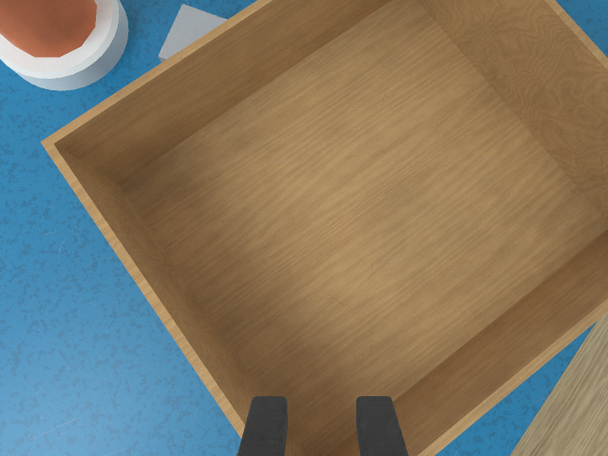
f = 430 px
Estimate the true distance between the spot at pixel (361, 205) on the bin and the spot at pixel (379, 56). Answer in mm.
111 millimetres
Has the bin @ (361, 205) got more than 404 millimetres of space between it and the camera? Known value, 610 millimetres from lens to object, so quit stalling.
yes
